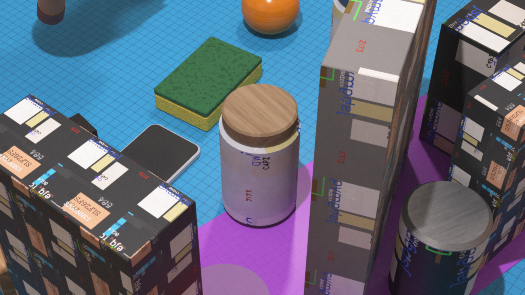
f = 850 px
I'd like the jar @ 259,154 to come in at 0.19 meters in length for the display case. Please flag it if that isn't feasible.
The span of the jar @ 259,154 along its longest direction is 0.139 meters.
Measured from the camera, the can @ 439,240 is 0.678 meters away.
